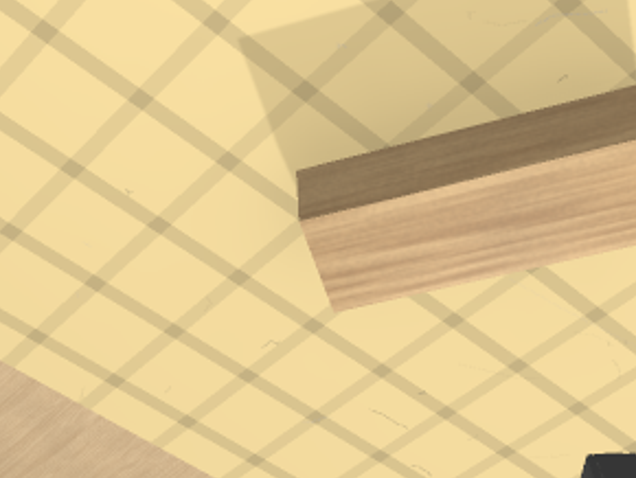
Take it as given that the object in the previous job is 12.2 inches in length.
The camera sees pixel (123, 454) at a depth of 66.7 inches.
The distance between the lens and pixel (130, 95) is 5.7 inches.
